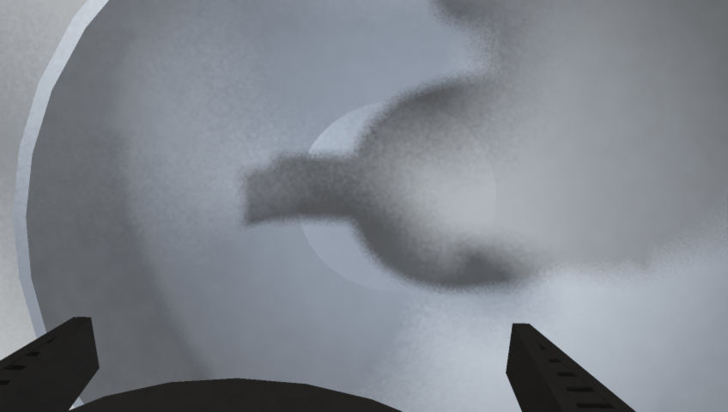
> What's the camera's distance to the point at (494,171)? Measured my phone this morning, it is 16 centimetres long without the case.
The camera is separated from the point at (494,171) by 18.8 centimetres.
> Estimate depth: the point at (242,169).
The range from the camera to the point at (242,169) is 18.2 centimetres.
